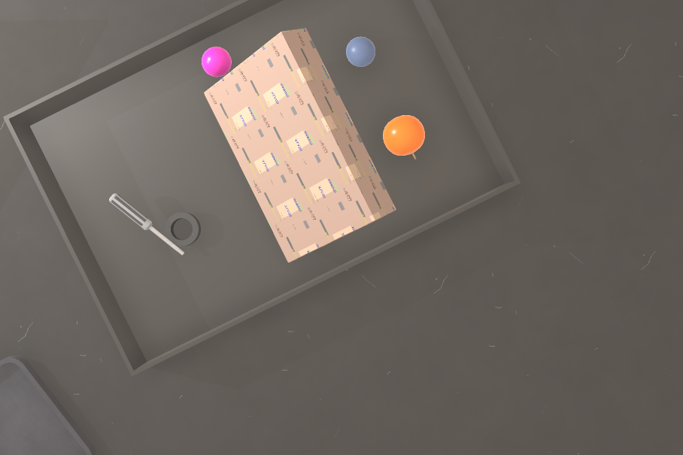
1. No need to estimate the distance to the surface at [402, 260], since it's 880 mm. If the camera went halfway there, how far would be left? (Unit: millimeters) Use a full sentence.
That comes to 440 mm.
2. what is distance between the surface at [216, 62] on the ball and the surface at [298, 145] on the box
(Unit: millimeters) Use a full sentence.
The direct distance between the surface at [216, 62] on the ball and the surface at [298, 145] on the box works out to 146 mm.
